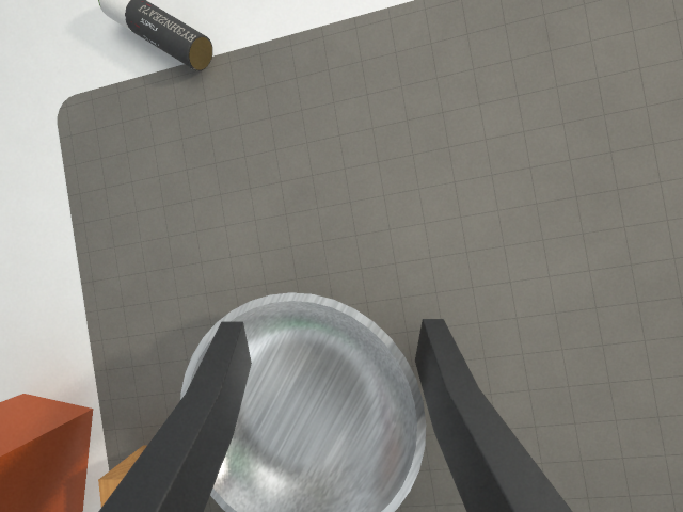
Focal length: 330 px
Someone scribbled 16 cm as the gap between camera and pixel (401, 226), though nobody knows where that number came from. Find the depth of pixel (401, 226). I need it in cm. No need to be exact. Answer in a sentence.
The range from the camera to pixel (401, 226) is 14 cm.
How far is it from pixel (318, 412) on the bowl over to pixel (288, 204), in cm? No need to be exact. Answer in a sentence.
In the real scene, pixel (318, 412) on the bowl and pixel (288, 204) are separated by 9 cm, point to point.
